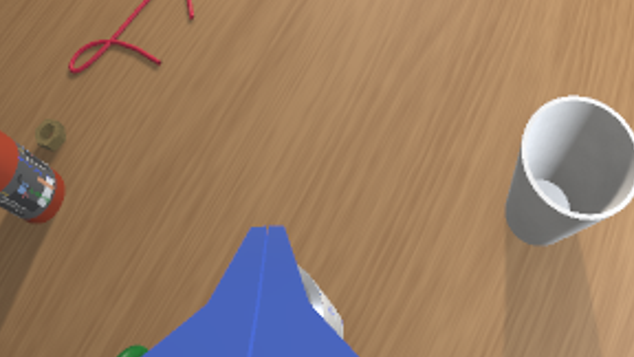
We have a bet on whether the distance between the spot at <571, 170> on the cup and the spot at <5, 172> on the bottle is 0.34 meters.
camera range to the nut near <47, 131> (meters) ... 0.45
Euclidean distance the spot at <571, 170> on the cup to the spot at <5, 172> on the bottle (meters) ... 0.41
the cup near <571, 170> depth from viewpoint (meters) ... 0.34
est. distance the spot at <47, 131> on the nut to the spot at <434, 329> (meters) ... 0.38
